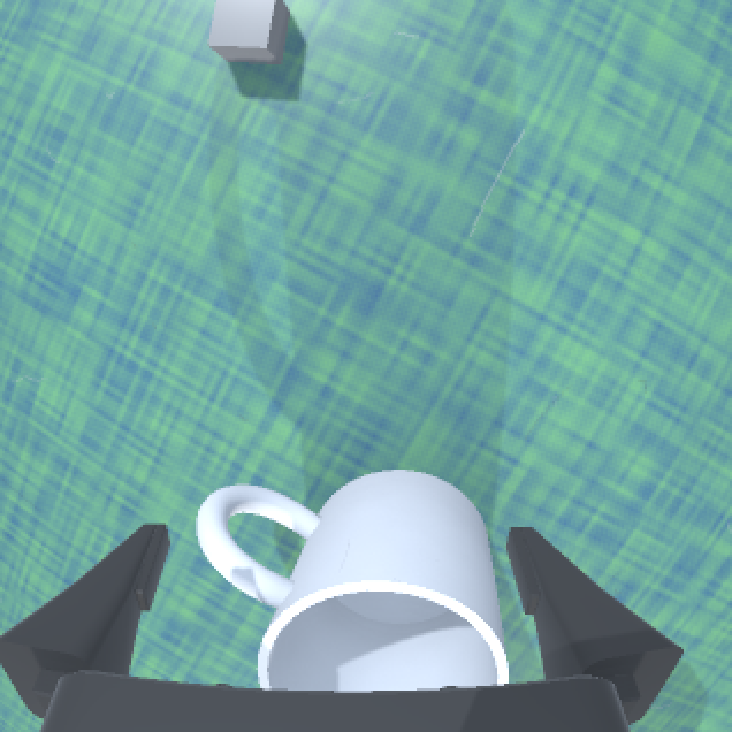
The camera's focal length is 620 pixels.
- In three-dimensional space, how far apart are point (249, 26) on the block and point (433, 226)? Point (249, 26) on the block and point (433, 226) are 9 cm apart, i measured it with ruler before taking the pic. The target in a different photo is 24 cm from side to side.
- 9 cm
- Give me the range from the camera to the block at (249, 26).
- approximately 17.6 cm
